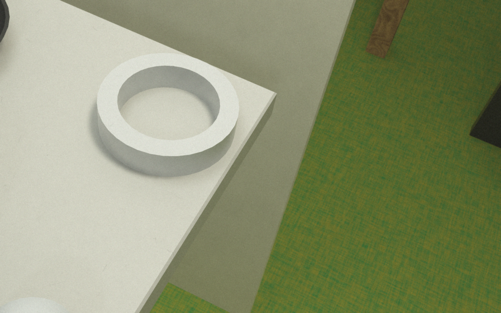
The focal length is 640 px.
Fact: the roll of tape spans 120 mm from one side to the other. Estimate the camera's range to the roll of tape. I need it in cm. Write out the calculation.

True size ≈ 12.0 cm (from the question)
Edges: (97, 114), (238, 114)
Size in the image = 238 − 97 = 141 px
Distance = focal length × true size / size in the image = 640 × 12.0 / 141 = 54.5 cm
